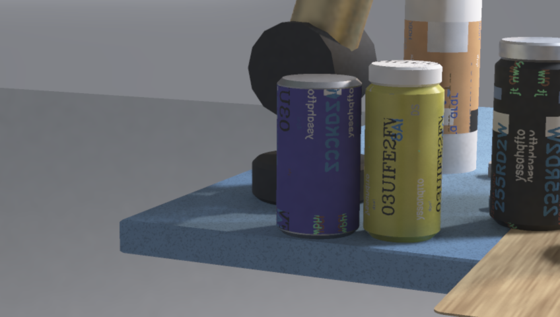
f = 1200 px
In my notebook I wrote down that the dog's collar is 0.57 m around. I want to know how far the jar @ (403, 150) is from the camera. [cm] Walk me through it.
True size ≈ 5.9 cm
Edge pixels: (364, 150), (442, 152)
Size in pixels = sqrt((442 - 364)^2 + (152 - 150)^2) = 78 px
Distance = focal length * true size / size in pixels = 1200 * 5.9 / 78 = 90.8 cm
